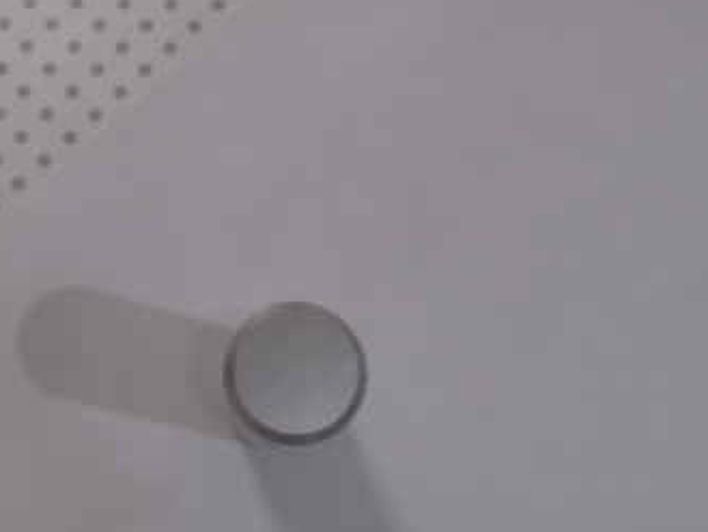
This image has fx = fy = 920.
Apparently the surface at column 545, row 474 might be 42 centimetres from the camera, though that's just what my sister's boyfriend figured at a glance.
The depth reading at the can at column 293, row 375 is 33 centimetres.
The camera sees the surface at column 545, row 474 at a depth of 47 centimetres.
